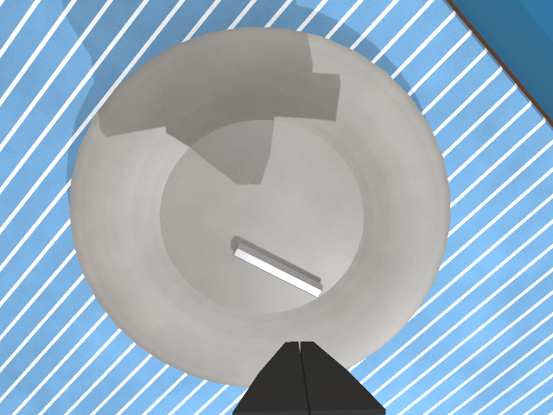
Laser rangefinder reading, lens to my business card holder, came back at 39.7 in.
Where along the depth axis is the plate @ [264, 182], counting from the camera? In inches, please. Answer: 9.2
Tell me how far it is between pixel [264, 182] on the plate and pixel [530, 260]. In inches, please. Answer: 7
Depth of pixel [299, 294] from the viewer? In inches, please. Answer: 10
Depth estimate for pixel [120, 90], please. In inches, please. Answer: 8
